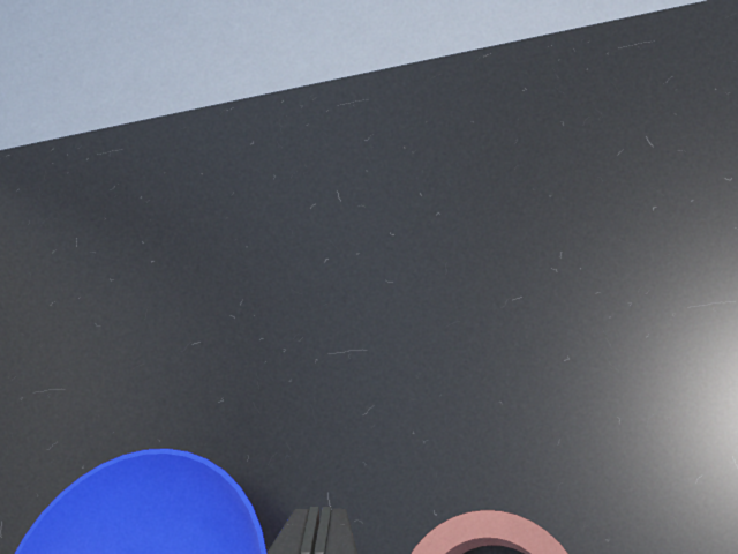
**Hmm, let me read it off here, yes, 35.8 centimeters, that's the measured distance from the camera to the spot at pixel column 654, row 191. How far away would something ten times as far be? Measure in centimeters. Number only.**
358

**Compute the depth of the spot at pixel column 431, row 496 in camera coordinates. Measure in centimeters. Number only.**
31.3

